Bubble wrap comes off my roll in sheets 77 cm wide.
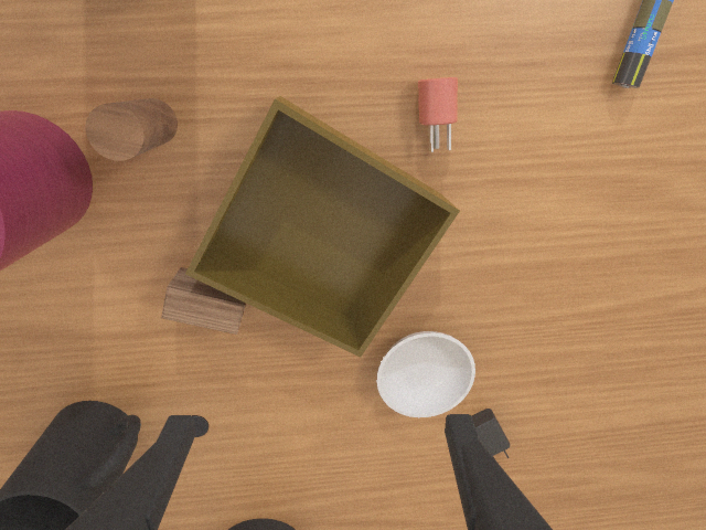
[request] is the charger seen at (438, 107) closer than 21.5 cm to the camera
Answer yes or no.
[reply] No
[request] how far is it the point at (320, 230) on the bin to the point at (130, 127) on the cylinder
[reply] ~15 cm
